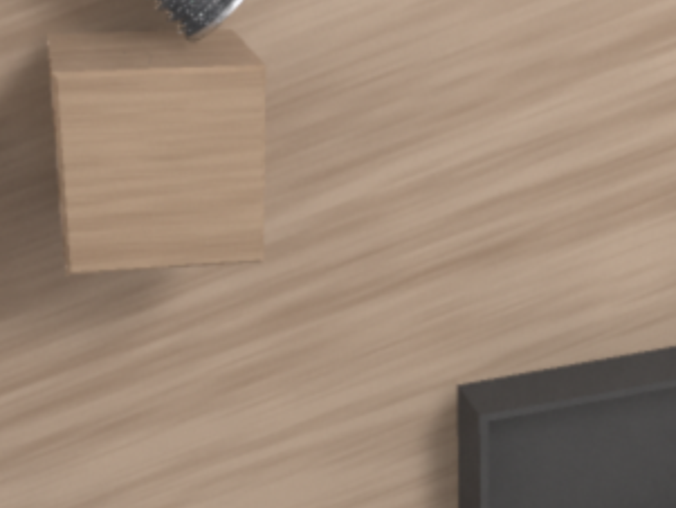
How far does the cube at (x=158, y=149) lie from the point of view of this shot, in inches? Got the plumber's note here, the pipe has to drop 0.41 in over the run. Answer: 8.7
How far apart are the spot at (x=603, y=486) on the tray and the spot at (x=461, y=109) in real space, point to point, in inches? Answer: 4.9
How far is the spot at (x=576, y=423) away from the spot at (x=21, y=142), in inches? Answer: 6.7
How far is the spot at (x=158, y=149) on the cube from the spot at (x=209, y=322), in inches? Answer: 2.9
